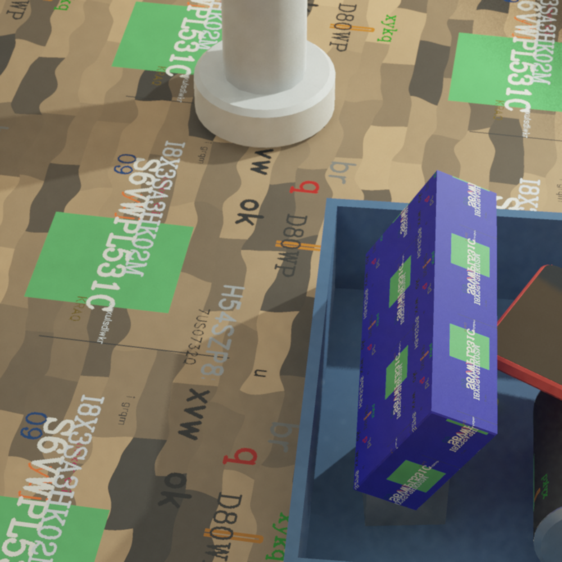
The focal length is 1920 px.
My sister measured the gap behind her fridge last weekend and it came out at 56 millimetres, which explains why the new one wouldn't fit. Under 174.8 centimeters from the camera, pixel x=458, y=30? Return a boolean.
True
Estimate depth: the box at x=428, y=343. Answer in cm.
103.8
